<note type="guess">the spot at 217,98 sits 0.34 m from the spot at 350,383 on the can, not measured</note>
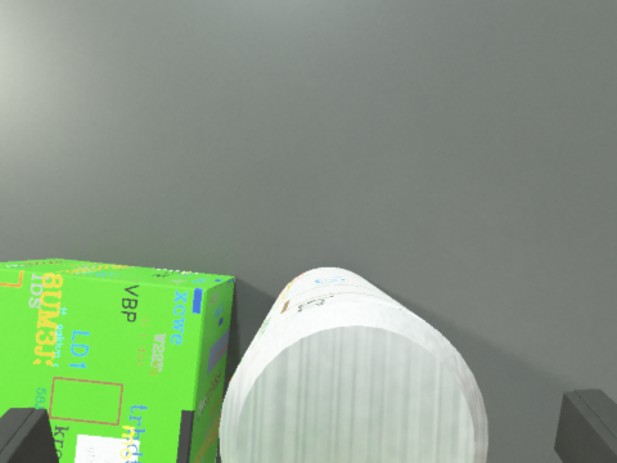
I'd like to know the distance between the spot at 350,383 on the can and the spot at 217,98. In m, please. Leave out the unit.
0.17
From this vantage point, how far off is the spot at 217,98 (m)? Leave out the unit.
0.23
